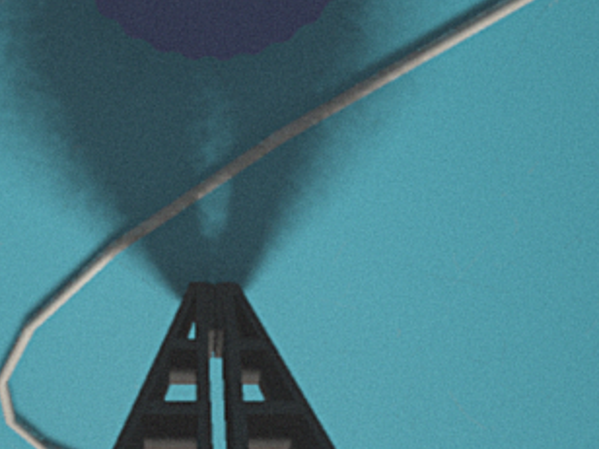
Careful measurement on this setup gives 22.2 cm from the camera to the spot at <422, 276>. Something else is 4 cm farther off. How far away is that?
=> 26.2 cm
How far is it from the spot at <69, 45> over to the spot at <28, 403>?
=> 16.5 cm
